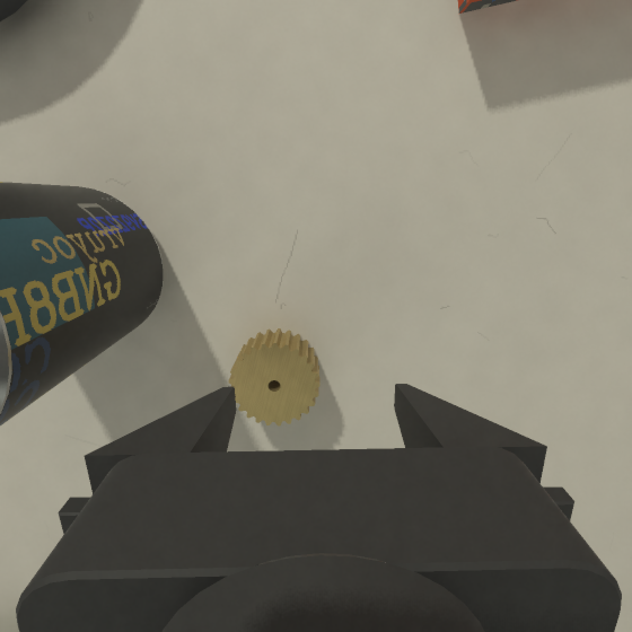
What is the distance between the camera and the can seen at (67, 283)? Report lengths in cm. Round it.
It's 12 centimeters away.
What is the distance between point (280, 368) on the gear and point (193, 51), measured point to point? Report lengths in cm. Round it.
Roughly 14 centimeters in a straight line.
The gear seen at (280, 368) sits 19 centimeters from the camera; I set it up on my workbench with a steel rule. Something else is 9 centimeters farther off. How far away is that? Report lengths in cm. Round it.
That would be 28 centimeters.
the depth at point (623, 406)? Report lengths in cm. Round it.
22 centimeters.
